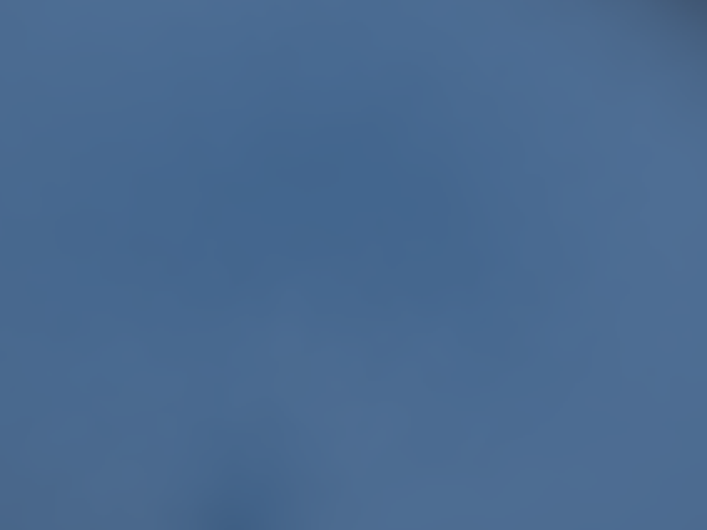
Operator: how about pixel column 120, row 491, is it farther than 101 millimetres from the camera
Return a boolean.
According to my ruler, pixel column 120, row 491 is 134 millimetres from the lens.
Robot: true
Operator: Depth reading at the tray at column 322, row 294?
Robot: 120 millimetres
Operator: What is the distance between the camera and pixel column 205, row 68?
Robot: 107 millimetres
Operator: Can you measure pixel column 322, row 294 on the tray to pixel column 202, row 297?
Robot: 14 millimetres
